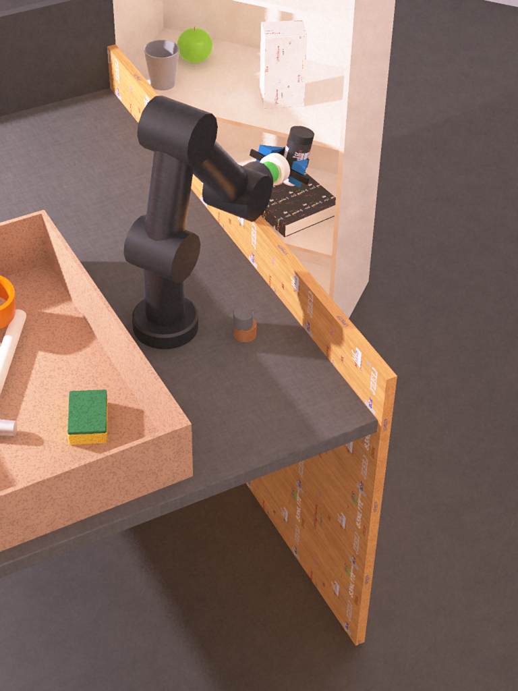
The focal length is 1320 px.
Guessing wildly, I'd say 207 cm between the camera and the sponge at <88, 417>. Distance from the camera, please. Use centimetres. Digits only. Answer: 214
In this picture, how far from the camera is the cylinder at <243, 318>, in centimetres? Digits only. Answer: 228
